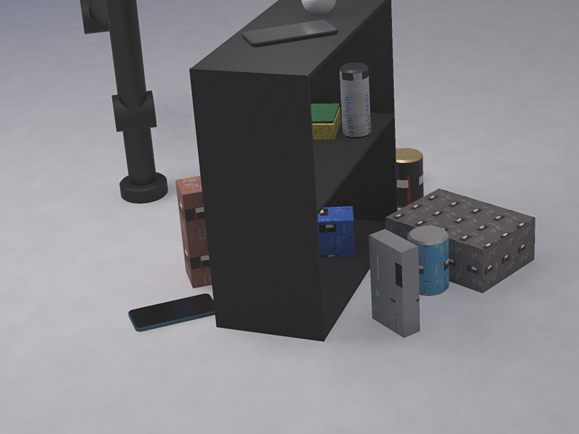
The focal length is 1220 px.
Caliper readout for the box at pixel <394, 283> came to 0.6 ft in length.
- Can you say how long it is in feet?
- 0.6 ft
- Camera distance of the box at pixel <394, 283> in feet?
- about 7.1 ft
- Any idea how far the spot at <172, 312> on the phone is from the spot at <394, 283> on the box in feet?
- about 1.4 ft
